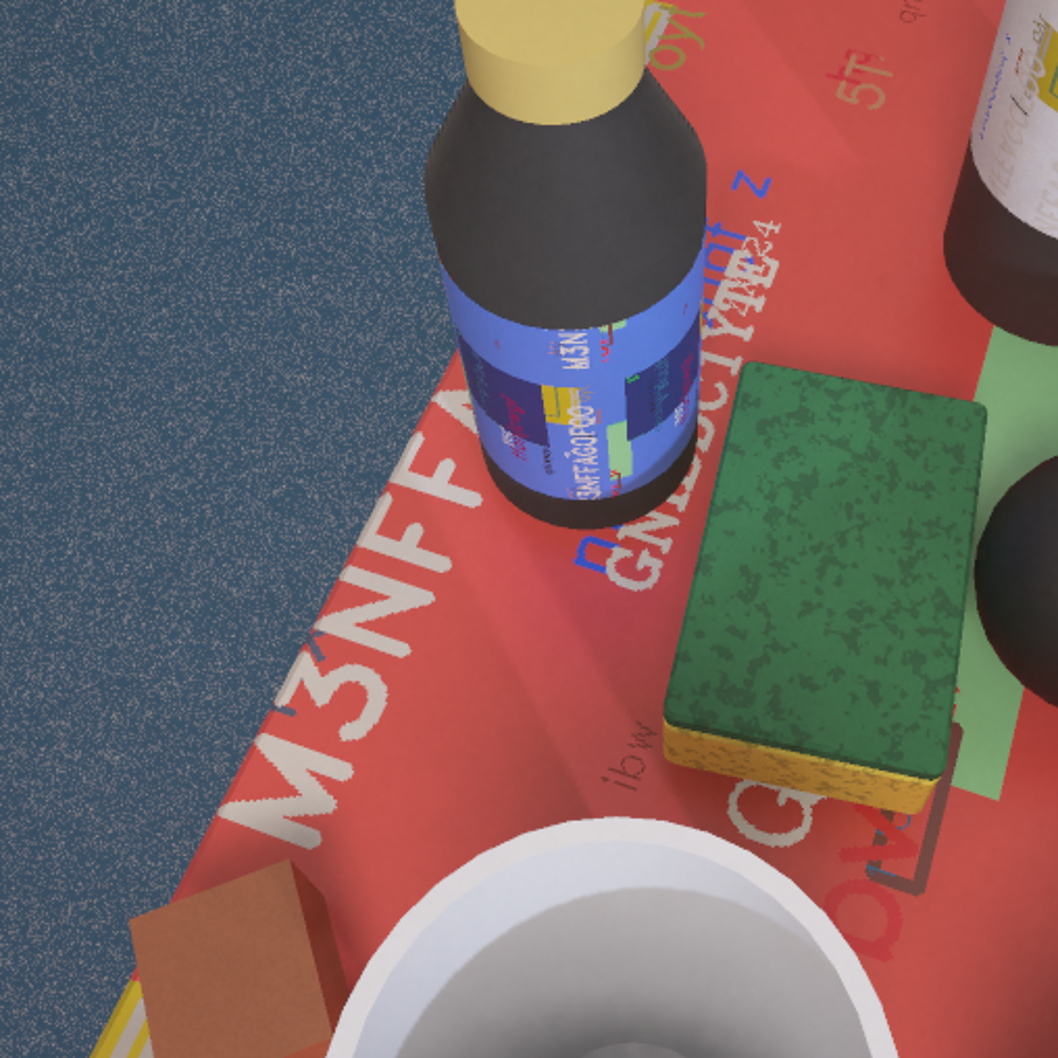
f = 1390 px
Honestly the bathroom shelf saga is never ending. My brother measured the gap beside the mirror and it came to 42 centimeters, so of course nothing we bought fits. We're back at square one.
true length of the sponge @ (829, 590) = 8.8 centimeters
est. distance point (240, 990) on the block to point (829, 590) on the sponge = 13.1 centimeters
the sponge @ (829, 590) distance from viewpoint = 28.1 centimeters
